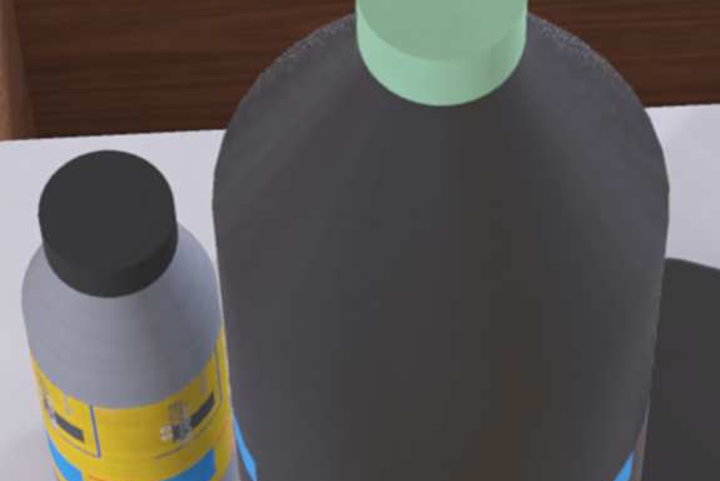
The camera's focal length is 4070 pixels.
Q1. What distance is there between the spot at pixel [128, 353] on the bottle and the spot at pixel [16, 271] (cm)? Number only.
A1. 13.2

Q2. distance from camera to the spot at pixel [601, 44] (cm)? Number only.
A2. 120.7

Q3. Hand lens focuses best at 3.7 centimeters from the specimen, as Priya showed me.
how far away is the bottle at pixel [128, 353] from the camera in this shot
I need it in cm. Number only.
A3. 91

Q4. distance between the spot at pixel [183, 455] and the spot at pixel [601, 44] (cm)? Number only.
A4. 29.3

